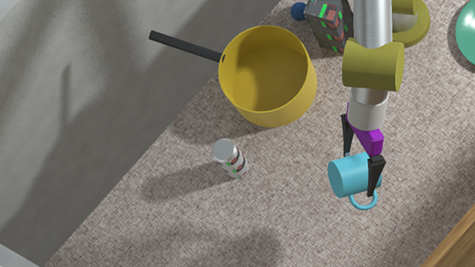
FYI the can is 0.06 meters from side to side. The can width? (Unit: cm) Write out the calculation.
Actual span ~ 6.0 cm (from the question)
So the width is 6.0 cm.
